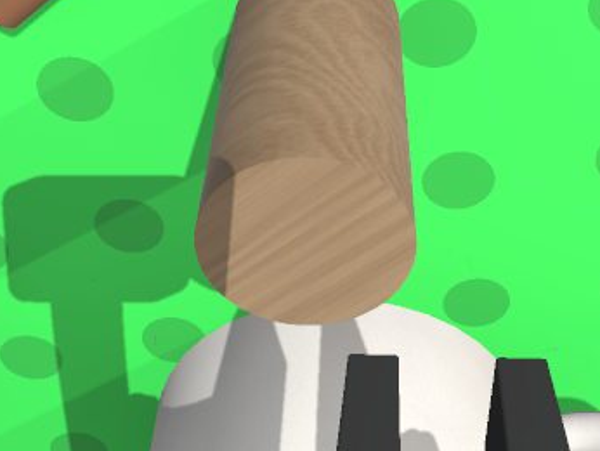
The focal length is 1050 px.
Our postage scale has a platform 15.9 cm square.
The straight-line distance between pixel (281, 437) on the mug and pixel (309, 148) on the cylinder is 9 cm.
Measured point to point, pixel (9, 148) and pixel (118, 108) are 2.6 cm apart.
